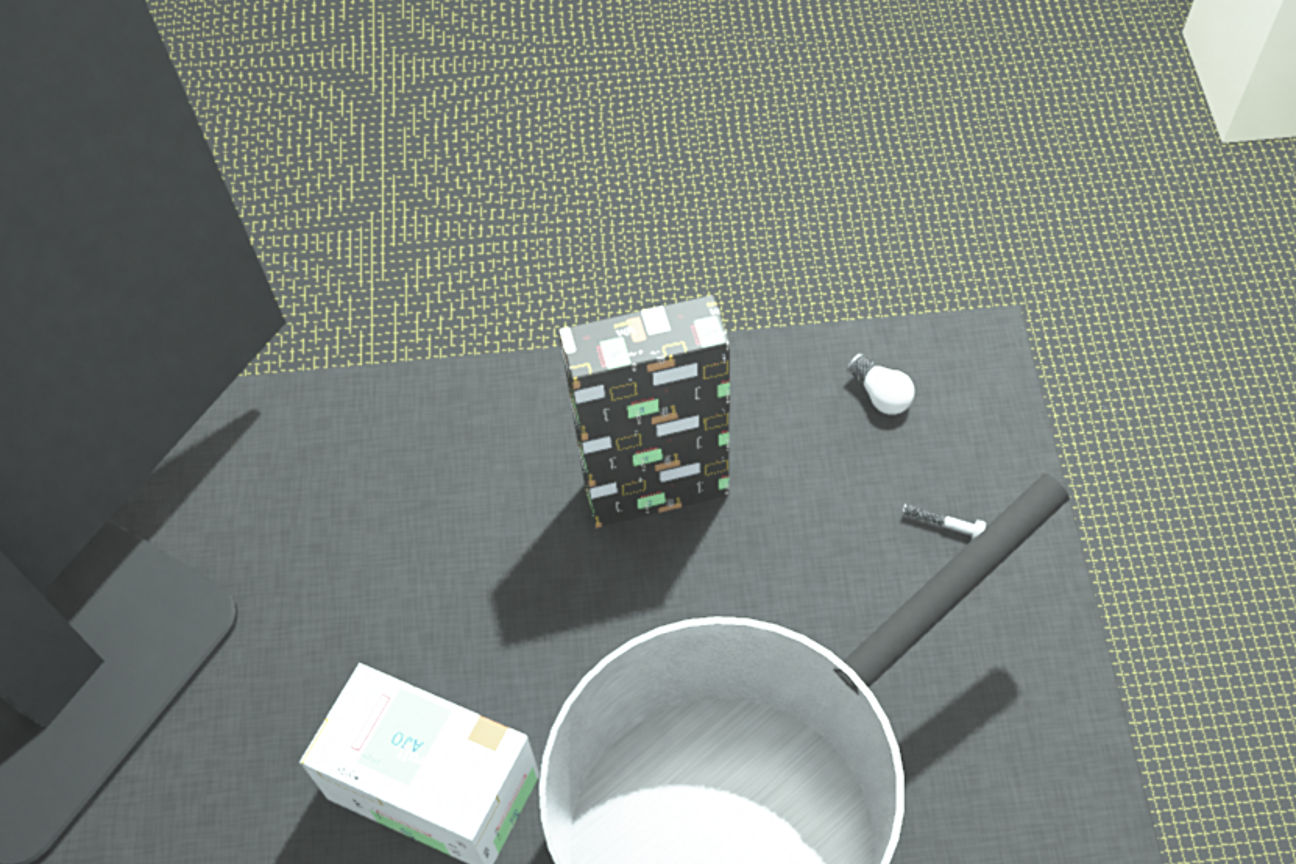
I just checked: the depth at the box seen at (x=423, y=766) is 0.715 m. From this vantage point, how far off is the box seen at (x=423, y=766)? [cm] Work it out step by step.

Distance ≈ 71.5 cm (from the question)
No estimate is needed, so the answer is 71.5 cm.
